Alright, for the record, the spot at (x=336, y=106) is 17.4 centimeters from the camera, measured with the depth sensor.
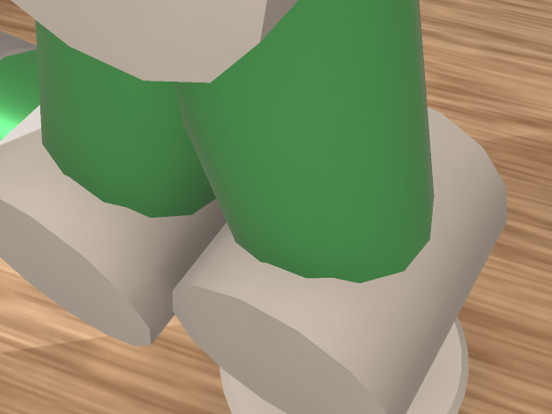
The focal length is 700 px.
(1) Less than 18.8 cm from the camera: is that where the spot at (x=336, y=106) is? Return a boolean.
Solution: True
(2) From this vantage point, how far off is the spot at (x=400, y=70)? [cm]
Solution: About 18.1 cm
